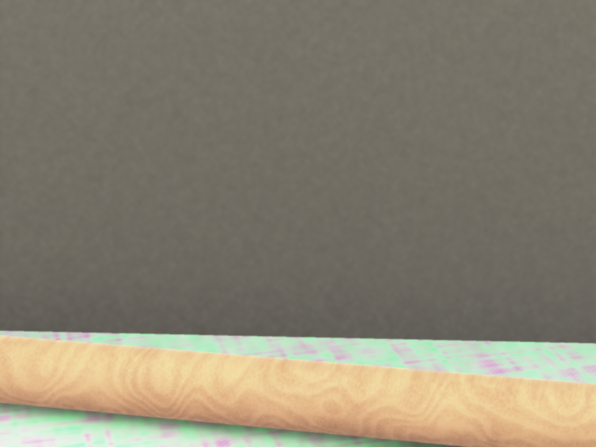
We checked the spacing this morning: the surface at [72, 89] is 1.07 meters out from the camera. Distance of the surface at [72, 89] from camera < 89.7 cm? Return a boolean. false
